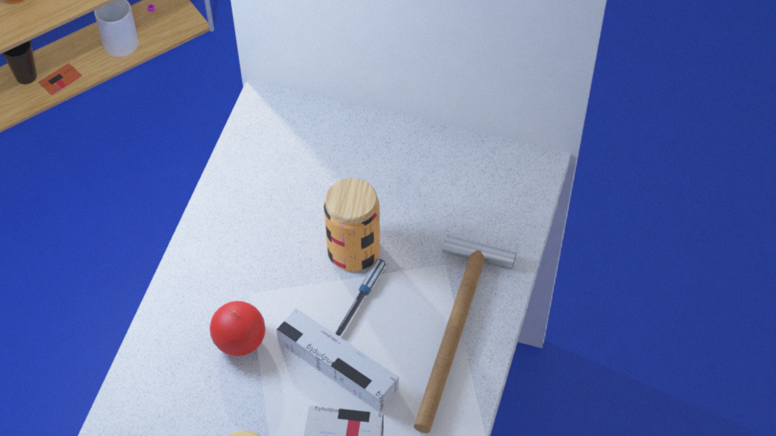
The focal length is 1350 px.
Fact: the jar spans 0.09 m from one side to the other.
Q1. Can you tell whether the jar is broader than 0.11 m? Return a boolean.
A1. False

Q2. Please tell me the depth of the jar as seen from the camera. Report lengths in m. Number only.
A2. 2.21

